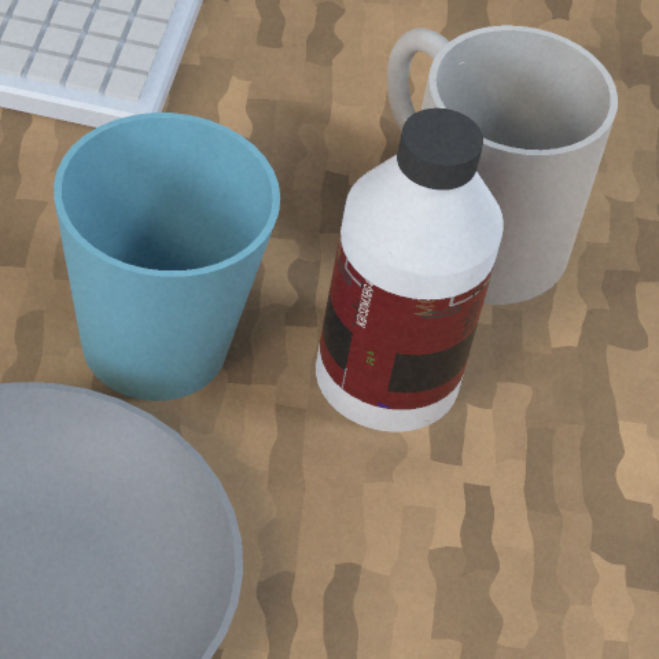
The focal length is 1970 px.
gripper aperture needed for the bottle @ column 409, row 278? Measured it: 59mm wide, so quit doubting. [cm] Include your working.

Actual size ≈ 5.9 cm (as stated)
No estimate is needed, so the answer is 5.9 cm.
